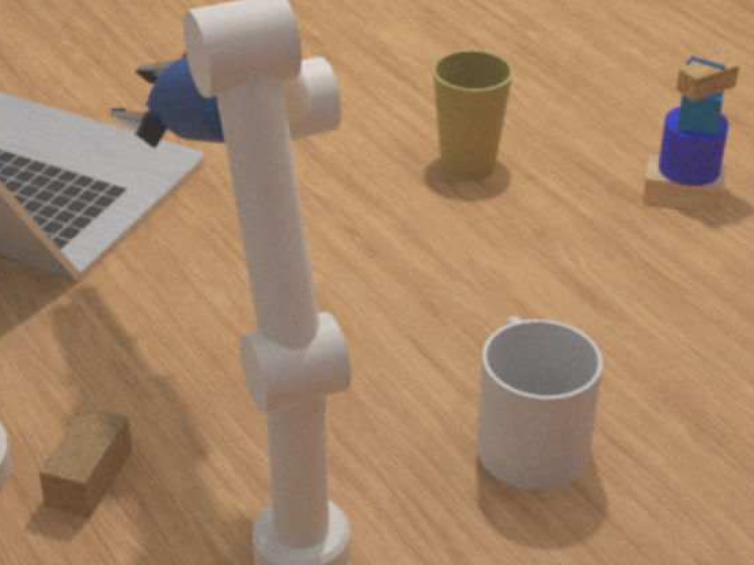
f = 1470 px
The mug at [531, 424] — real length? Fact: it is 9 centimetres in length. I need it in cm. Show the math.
Real size ≈ 9.0 cm, as given
So the length is 9.0 cm.
